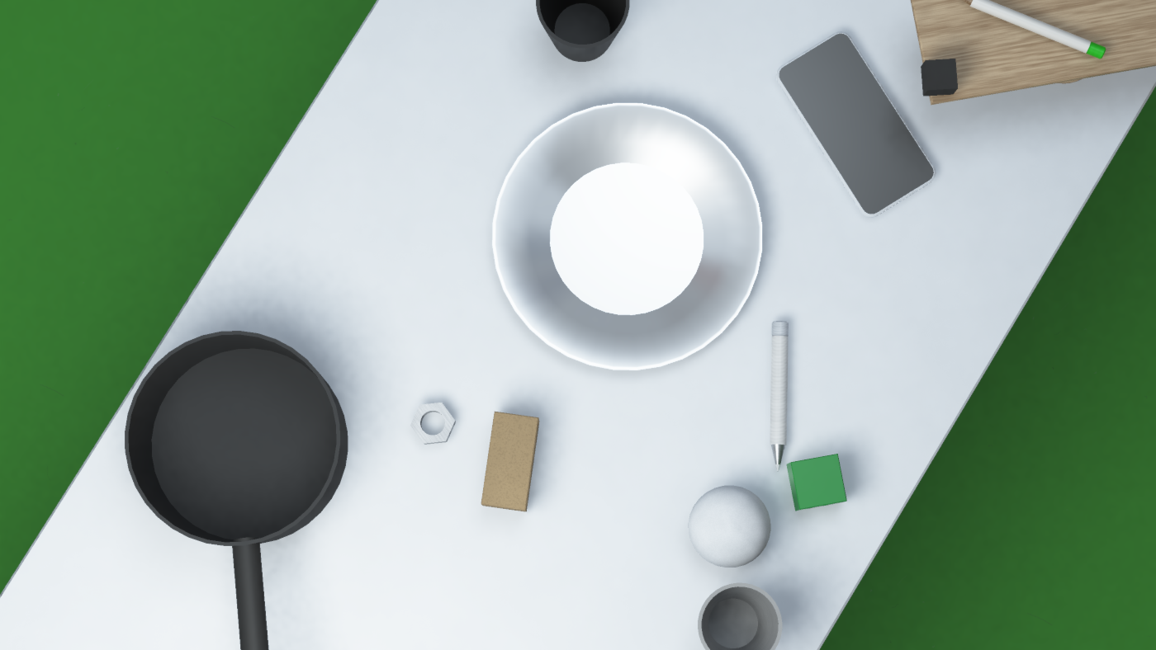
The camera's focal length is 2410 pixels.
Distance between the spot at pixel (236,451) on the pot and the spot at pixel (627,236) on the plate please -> Straight line: 0.37 m.
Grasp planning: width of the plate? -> About 0.22 m.
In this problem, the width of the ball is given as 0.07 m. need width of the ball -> According to the information above, 0.07 m.
